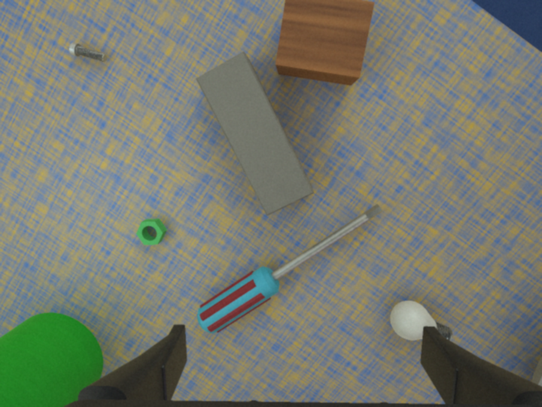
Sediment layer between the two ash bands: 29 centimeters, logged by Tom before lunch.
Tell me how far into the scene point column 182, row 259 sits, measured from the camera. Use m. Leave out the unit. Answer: 0.249
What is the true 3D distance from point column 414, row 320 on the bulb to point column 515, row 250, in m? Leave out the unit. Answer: 0.082
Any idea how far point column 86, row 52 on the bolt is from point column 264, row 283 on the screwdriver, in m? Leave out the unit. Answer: 0.182
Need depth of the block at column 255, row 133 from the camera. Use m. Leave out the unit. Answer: 0.203
